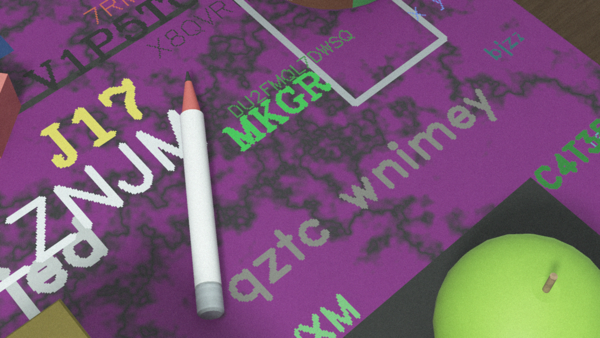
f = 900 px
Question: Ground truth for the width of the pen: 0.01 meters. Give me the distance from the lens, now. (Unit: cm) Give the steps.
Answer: Actual size: about 1.0 cm (as stated)
Endpoints: (186, 196), (211, 194)
Size in pixels = sqrt((211 - 186)^2 + (196 - 194)^2) = 25 px
Distance = focal length * actual size / size in pixels = 900 * 1.0 / 25 = 36.0 cm
